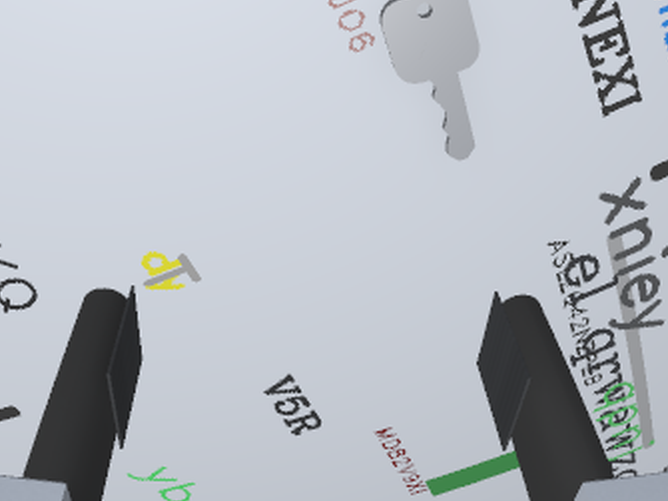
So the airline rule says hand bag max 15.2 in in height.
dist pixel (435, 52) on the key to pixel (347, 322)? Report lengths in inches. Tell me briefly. About 3.7 in apart.
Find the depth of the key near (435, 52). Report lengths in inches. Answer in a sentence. That's 7 in.
